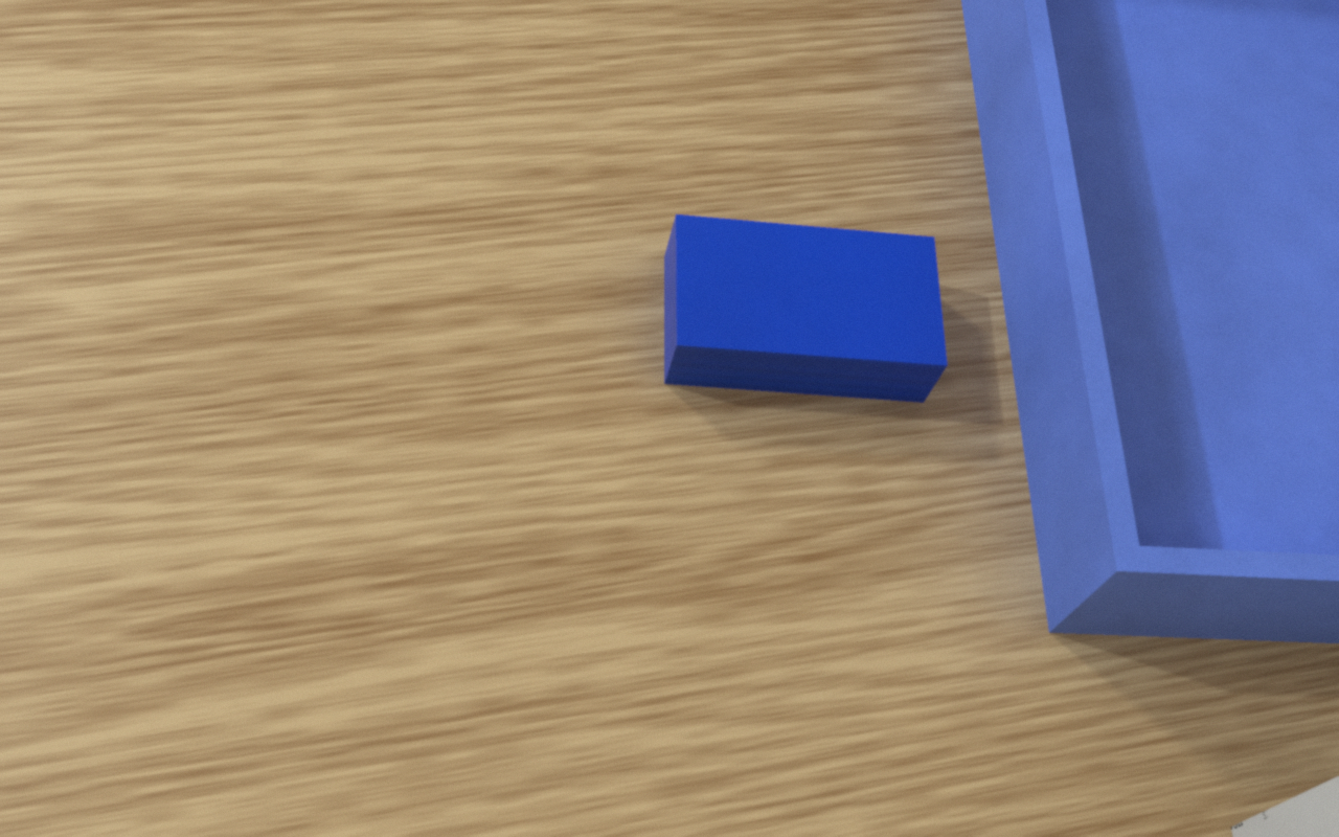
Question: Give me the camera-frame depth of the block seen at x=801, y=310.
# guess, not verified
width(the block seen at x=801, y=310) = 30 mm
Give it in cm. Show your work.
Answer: True span ≈ 4.7 cm
Opposite edges: (800, 392), (812, 226)
Span in pixels = √((812 - 800)² + (392 - 226)²) = 166 px
Focal length ≈ 1530 px
Distance = focal length · true span / span in pixels = 1530 · 4.7 / 166 = 43.3 cm
